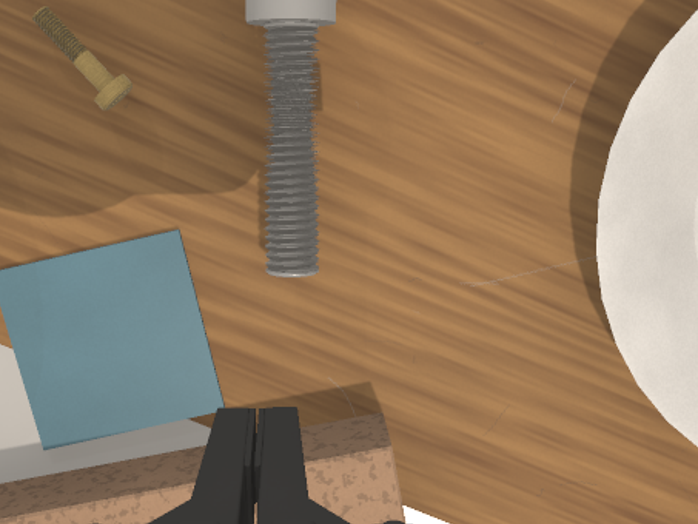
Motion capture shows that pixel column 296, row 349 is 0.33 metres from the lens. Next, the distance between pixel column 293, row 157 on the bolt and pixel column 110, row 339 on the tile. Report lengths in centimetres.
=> Around 10.2 cm.
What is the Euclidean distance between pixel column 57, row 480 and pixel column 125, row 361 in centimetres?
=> Around 5.3 cm.
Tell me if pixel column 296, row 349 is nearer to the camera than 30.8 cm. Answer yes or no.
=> No.
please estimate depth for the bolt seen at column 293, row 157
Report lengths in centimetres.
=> Around 29.2 cm.
